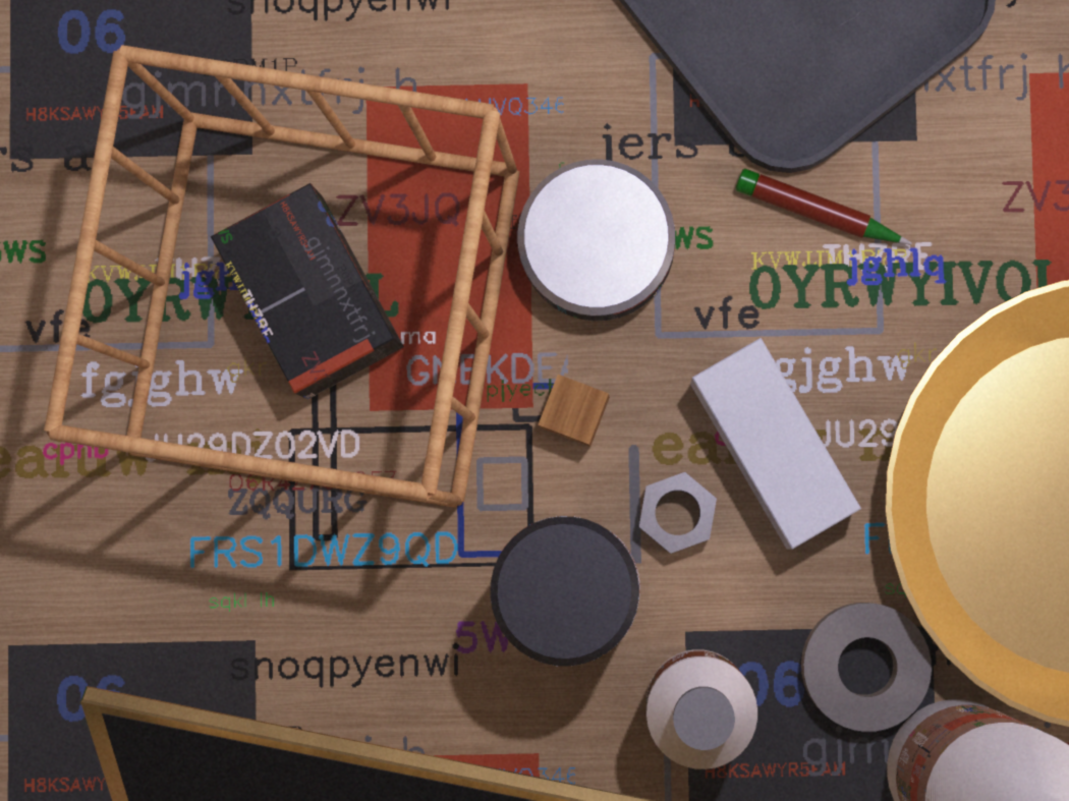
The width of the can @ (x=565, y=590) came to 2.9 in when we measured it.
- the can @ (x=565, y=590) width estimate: 2.9 in
